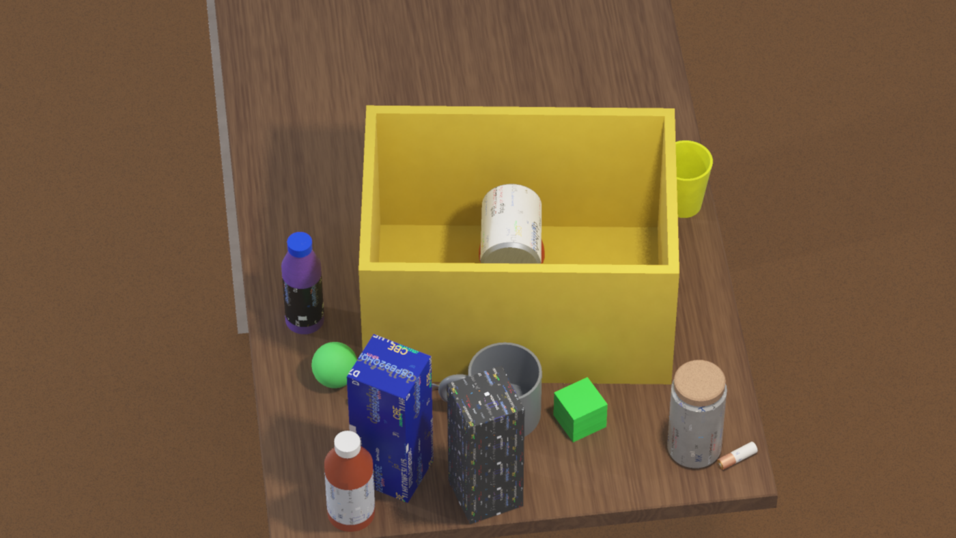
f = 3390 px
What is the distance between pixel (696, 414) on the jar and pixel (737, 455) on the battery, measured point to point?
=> 0.4 feet
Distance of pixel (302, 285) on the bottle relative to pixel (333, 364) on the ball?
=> 0.3 feet
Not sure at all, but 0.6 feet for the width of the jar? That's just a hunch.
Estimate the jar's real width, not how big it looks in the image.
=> 0.2 feet
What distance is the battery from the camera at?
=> 13.5 feet
